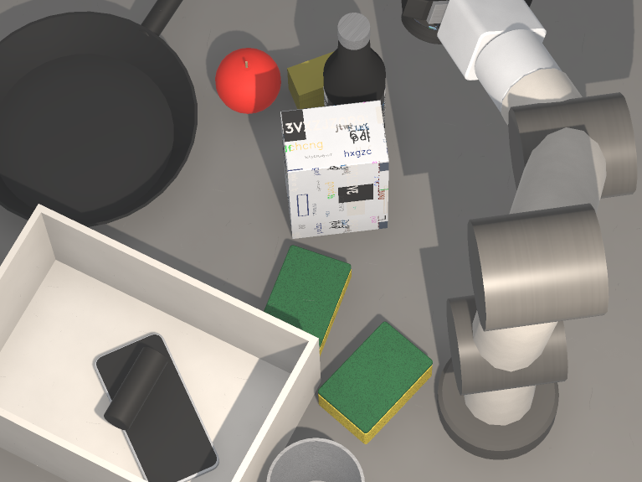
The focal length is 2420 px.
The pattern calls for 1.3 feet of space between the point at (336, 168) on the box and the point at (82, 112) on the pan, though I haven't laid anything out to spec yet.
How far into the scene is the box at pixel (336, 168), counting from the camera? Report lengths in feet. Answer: 7.4
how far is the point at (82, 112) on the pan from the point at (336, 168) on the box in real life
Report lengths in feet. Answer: 1.1
